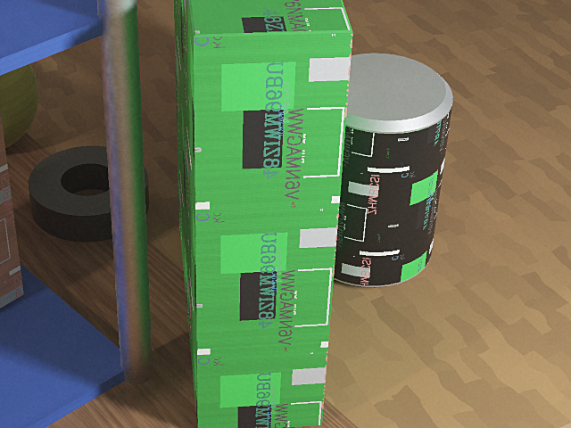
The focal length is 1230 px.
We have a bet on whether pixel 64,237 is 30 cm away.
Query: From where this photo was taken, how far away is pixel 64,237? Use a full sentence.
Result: The camera depth at pixel 64,237 is 69.7 cm.
